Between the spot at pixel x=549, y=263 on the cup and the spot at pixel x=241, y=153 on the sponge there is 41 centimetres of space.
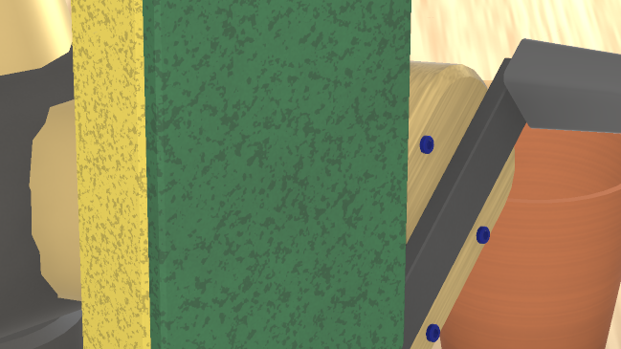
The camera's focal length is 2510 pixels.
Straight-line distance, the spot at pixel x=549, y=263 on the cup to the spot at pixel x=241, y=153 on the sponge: 41 centimetres.
